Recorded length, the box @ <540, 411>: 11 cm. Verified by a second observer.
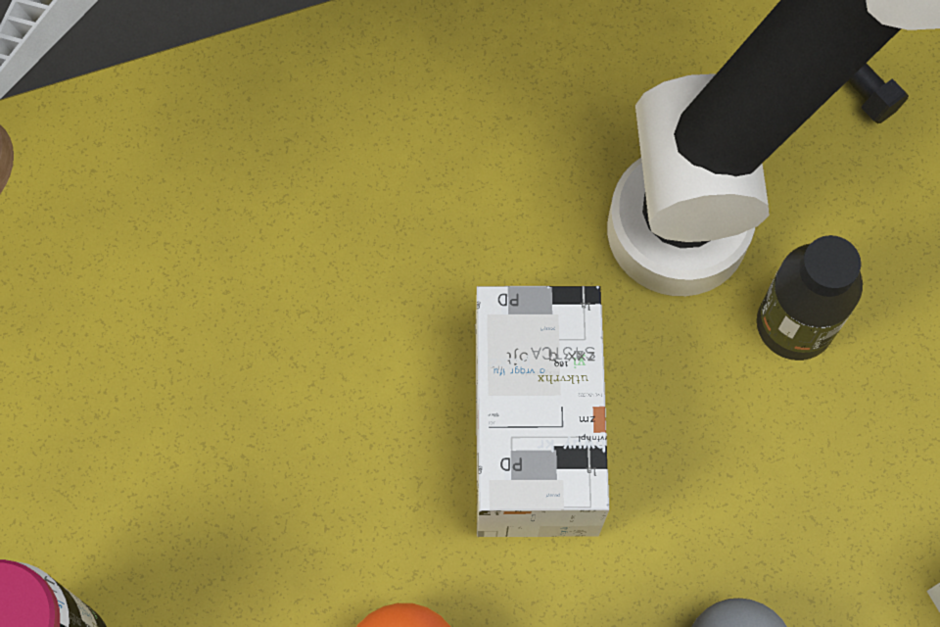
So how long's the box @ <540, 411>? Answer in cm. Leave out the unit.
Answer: 11
